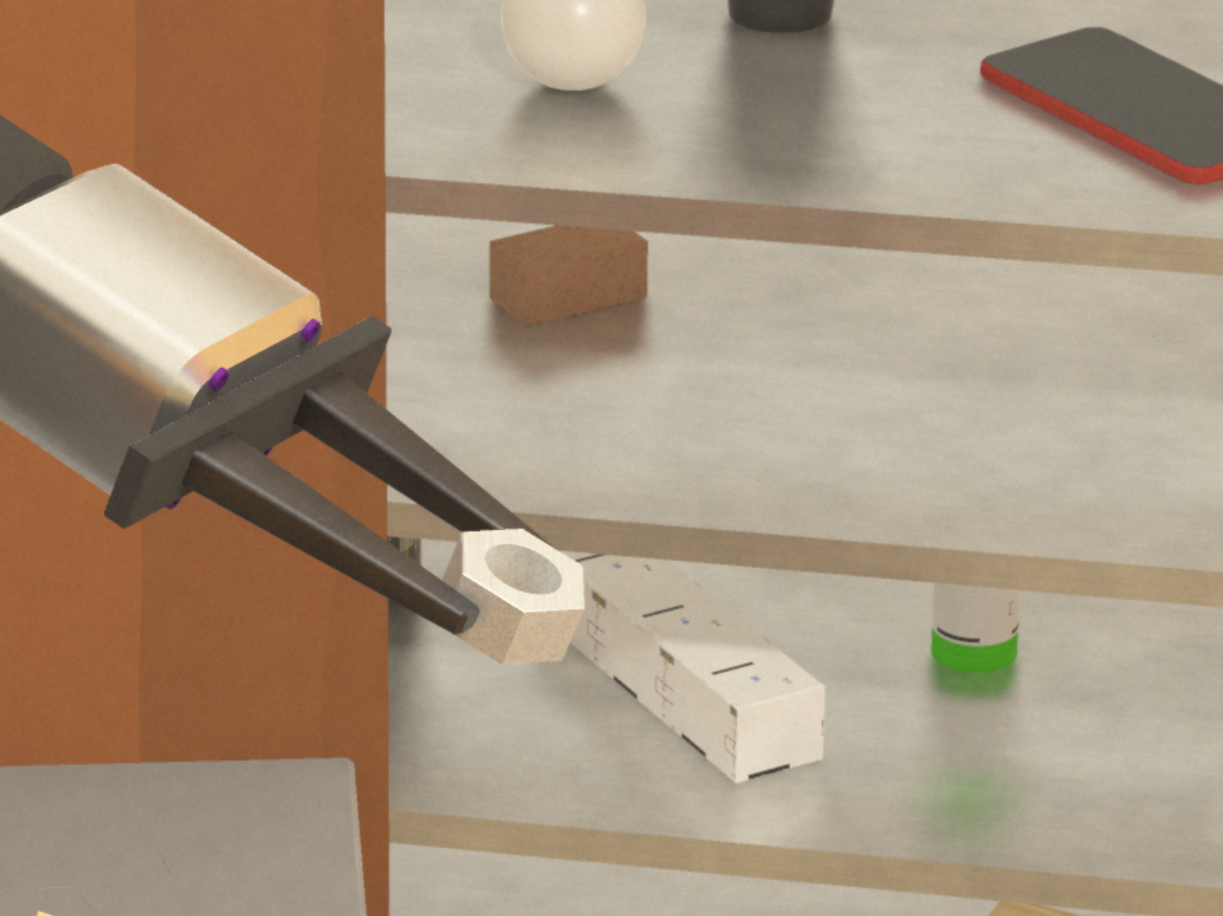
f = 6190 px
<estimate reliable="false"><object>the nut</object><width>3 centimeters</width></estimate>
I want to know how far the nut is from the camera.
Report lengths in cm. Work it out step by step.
True size: about 2.8 cm
Edges: (447, 568), (576, 624)
Apparent size = sqrt((576 - 447)^2 + (624 - 568)^2) = 141 px
Distance = focal length * true size / apparent size = 6190 * 2.8 / 141 = 122.9 cm
